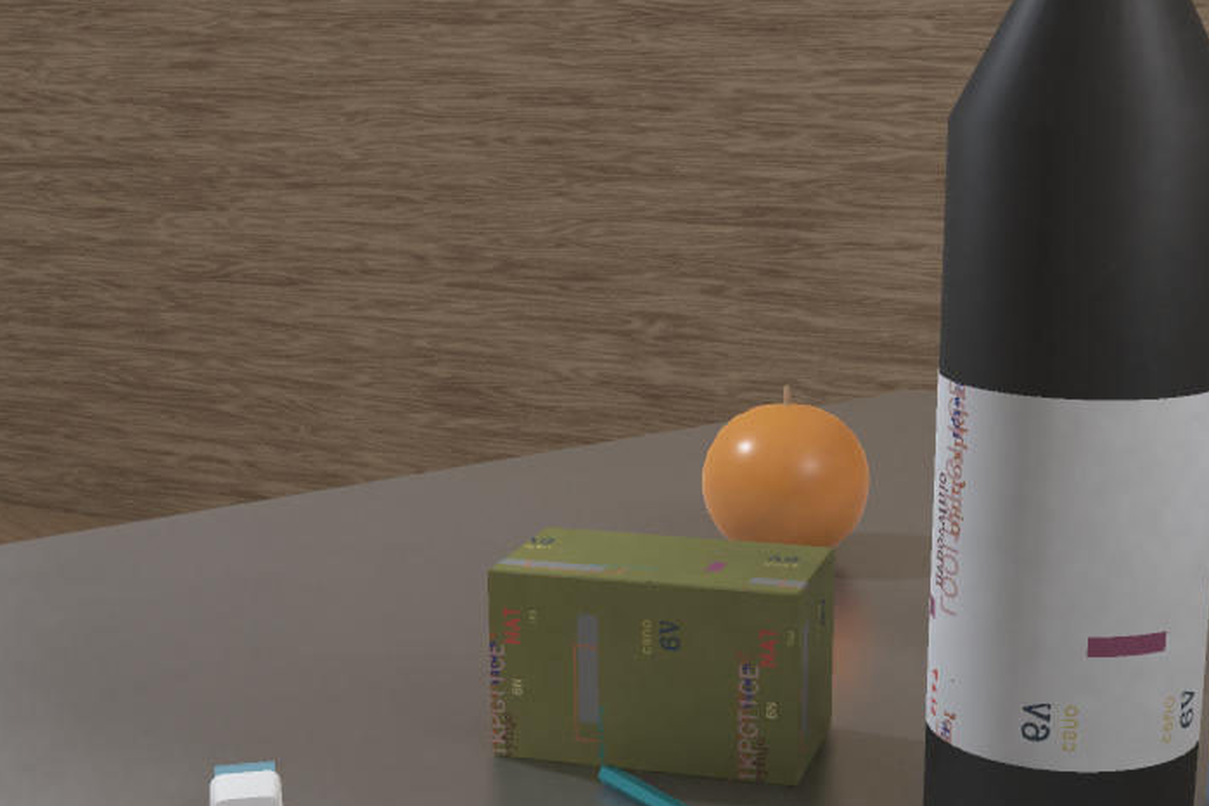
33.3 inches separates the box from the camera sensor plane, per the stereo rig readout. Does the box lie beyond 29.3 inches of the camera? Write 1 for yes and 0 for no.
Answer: 1
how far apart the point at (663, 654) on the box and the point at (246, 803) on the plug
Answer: around 7.5 inches
